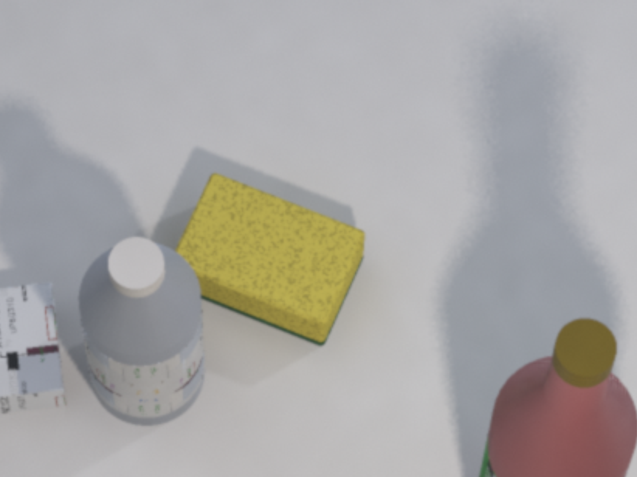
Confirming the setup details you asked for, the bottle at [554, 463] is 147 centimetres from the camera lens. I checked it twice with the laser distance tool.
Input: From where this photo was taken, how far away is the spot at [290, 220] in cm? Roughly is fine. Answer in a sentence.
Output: The distance between the lens and the spot at [290, 220] is 168 centimetres.
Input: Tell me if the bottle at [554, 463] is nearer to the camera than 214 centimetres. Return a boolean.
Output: True
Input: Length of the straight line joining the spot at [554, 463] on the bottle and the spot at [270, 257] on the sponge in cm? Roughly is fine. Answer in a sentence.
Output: Between the spot at [554, 463] on the bottle and the spot at [270, 257] on the sponge, the distance is 26 centimetres.
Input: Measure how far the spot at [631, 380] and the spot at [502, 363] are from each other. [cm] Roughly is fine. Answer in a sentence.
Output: The vector from the spot at [631, 380] to the spot at [502, 363] has a length of 7 centimetres.
